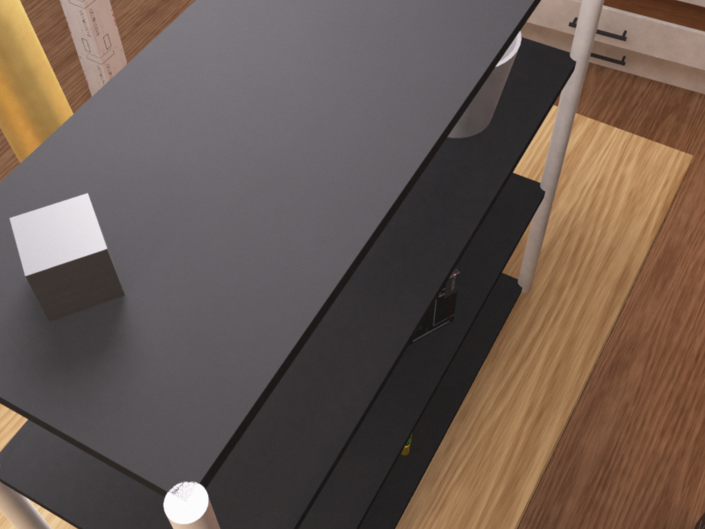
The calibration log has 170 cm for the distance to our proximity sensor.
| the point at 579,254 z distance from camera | 101.8 cm |
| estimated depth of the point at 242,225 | 41 cm |
